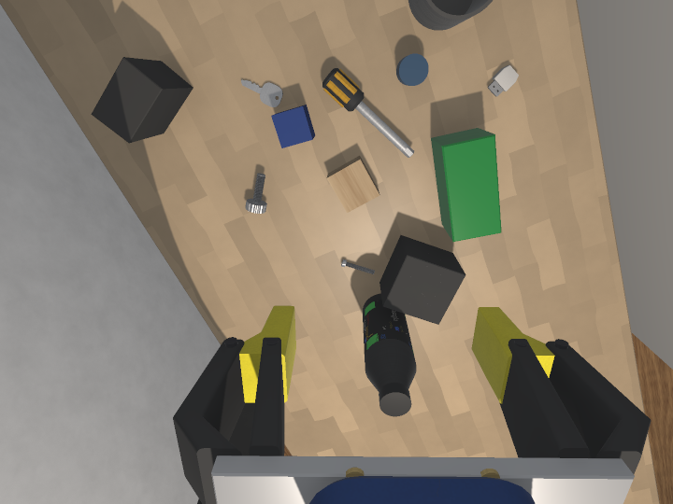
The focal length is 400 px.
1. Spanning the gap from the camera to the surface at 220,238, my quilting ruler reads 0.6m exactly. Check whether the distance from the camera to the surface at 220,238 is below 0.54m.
No.
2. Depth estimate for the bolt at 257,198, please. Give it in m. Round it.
0.55m.
